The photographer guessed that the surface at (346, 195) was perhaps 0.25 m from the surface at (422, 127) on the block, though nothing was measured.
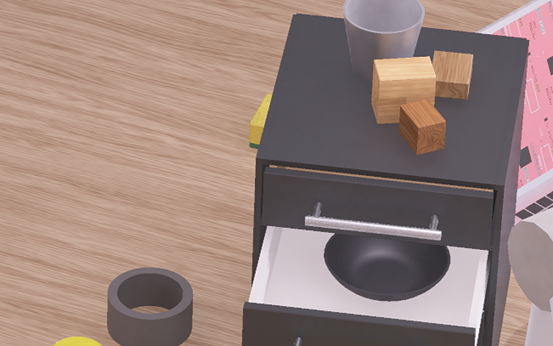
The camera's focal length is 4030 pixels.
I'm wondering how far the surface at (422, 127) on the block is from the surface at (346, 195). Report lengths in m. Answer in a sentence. From the surface at (422, 127) on the block to the surface at (346, 195) it is 0.11 m.
